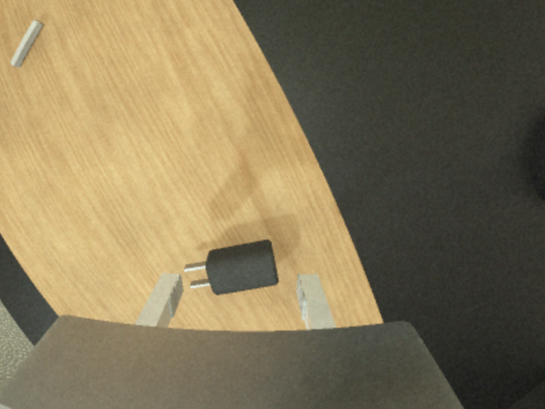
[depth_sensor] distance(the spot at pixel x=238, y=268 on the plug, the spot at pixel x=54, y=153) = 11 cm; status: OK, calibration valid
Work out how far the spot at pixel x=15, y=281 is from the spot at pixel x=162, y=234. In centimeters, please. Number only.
12.2

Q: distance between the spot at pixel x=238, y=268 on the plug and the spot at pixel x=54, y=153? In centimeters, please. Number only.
11

